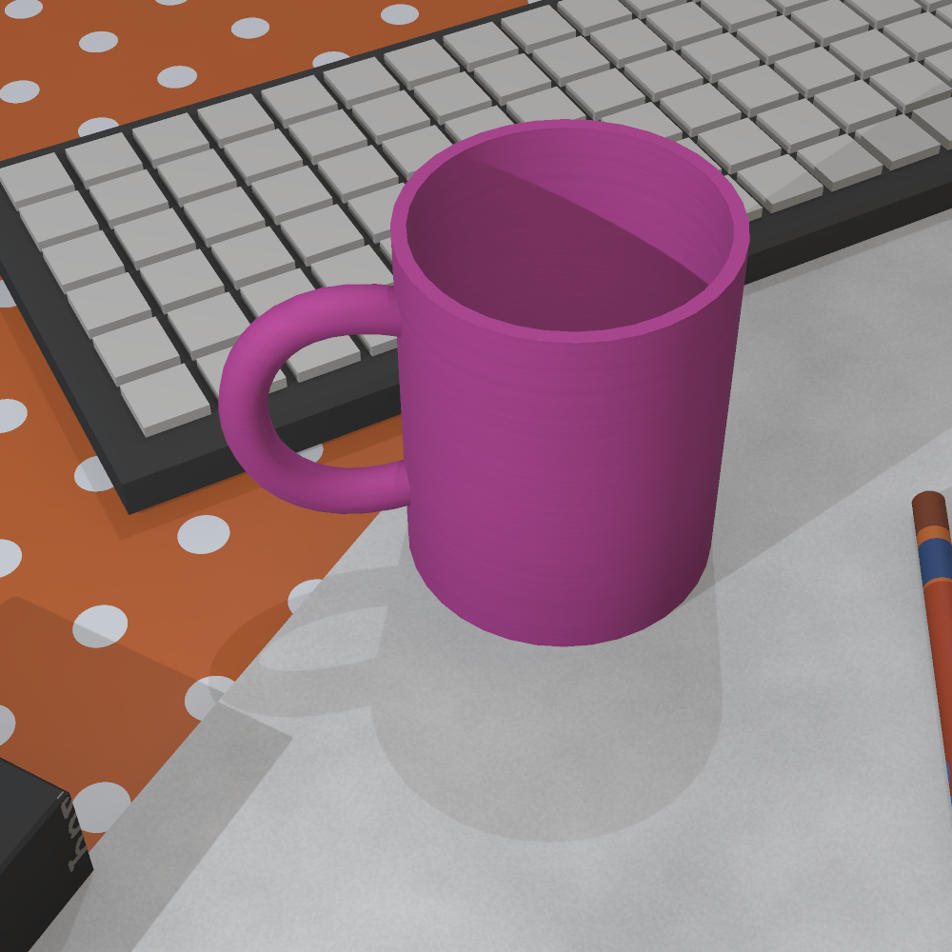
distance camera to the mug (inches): 13
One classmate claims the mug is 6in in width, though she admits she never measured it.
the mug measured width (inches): 4
